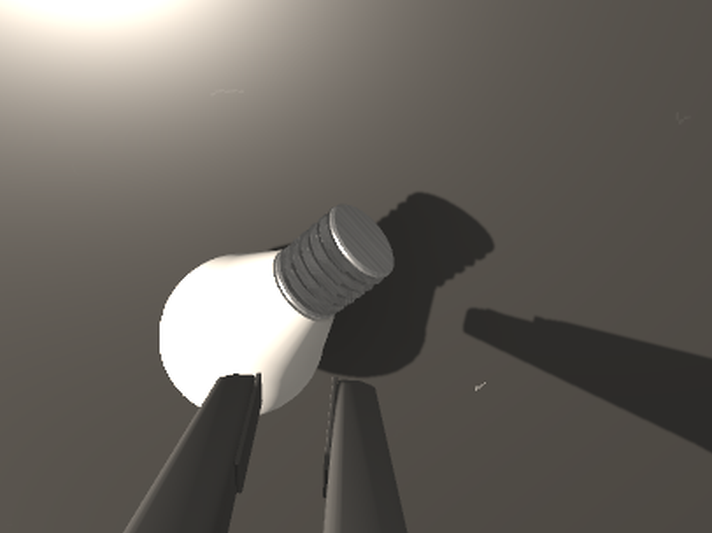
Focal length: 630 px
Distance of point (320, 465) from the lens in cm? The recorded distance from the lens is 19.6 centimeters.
19.6 cm.
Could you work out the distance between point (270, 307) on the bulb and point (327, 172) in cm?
3.7 cm.
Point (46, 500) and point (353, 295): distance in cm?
18.2 cm.
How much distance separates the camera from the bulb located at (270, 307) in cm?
13.4 cm.
